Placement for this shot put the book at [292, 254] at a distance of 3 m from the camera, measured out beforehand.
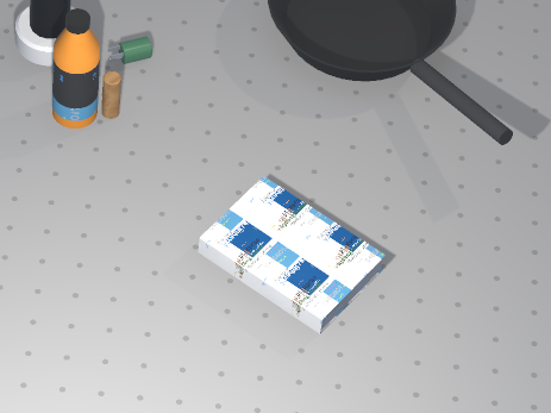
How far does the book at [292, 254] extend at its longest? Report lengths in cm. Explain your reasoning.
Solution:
Depth ≈ 300.0 cm, as given
Edges: (228, 211), (356, 297)
Apparent size = √((356 - 228)² + (297 - 211)²) = 154 px
Focal length ≈ 2690 px
True size = depth · apparent size / focal length = 300.0 · 154 / 2690 = 17.2 cm
